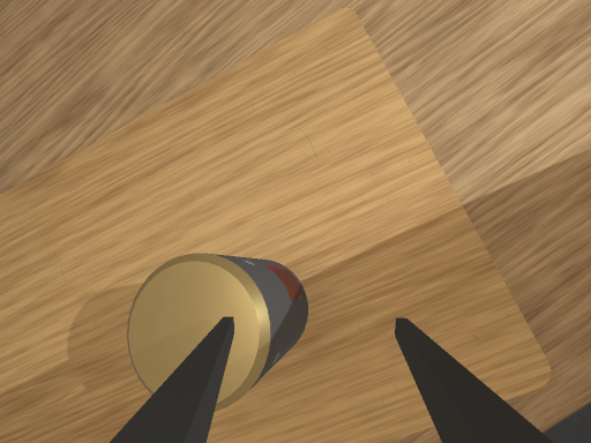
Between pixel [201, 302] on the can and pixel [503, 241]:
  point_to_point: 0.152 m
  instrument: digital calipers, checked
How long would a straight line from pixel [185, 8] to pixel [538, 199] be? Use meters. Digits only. 0.249
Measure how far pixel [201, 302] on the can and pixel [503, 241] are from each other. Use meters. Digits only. 0.152
